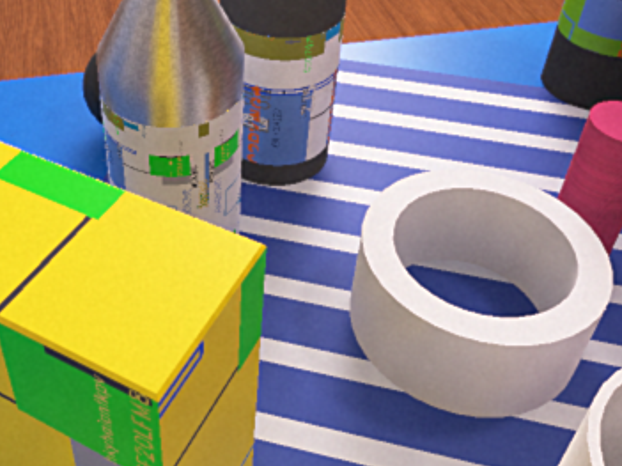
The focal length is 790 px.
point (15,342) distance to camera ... 14.4 cm
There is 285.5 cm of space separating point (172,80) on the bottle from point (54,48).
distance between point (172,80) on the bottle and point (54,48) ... 285.5 cm
